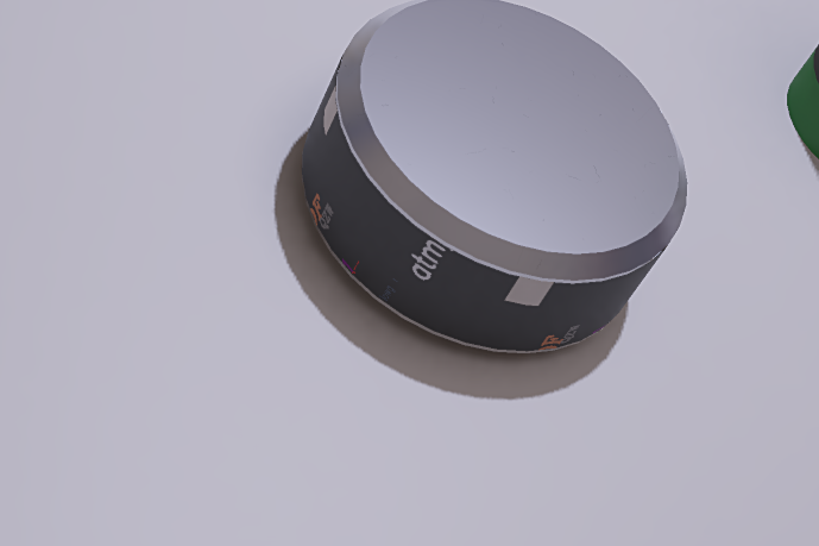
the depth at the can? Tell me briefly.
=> The camera depth at the can is 363 mm.
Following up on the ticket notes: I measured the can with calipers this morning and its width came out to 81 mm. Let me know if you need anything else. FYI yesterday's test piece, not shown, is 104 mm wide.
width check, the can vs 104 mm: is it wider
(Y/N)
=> N
